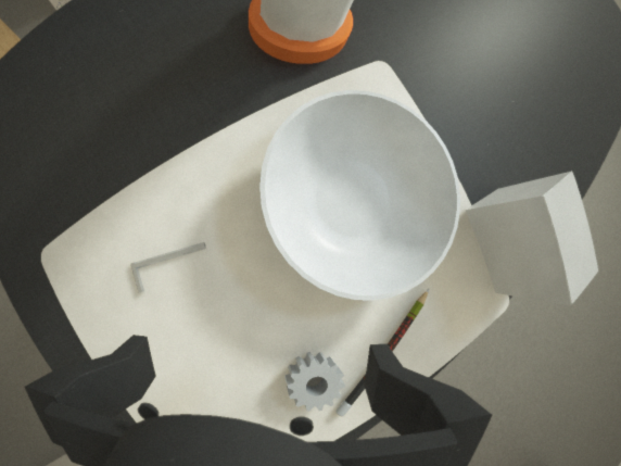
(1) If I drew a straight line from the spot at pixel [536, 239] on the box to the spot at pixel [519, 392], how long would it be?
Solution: 68.7 inches.
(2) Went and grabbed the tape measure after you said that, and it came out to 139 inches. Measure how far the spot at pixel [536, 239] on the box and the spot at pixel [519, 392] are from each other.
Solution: 139 inches.
